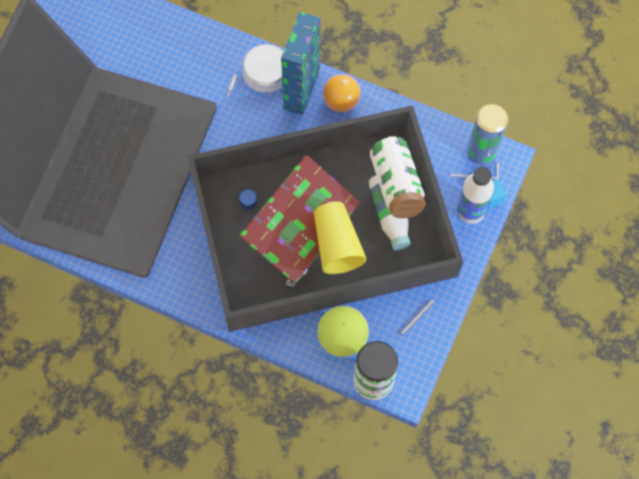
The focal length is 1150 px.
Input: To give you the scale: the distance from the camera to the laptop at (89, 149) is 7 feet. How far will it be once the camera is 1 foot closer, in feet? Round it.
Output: 6 feet
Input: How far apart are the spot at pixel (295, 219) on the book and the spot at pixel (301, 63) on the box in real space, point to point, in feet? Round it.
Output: 1 foot
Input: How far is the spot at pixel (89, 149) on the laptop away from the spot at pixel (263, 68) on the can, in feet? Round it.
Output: 1 foot
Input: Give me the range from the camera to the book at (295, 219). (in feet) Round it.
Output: 7 feet
